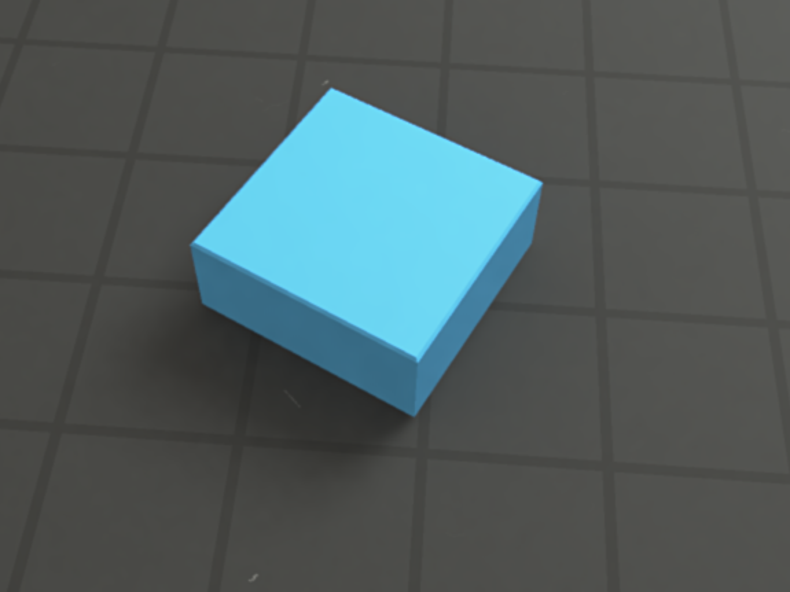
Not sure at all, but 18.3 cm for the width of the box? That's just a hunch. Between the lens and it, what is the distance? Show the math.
Actual size: about 7.0 cm
Edges: (250, 177), (488, 305)
Size in the image = sqrt((488 - 250)^2 + (305 - 177)^2) = 270 px
Focal length: about 1150 px
Depth = focal length * actual size / size in the image = 1150 * 7.0 / 270 = 29.8 cm
